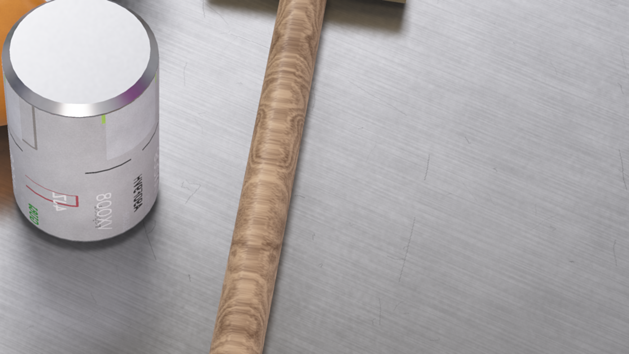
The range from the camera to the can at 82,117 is 102.8 centimetres.
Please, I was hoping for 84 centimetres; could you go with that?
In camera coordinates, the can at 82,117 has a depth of 102.8 centimetres.
